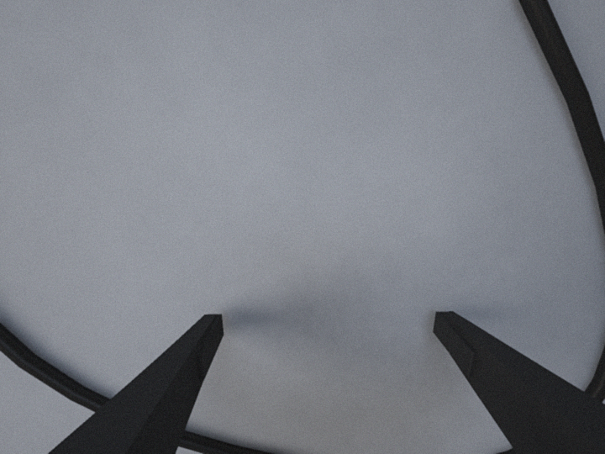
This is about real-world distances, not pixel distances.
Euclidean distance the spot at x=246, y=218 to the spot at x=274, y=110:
4.5 centimeters
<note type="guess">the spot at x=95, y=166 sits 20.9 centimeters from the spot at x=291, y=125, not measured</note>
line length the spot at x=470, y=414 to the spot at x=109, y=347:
17.9 centimeters
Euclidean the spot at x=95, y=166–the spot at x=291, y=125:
8.1 centimeters
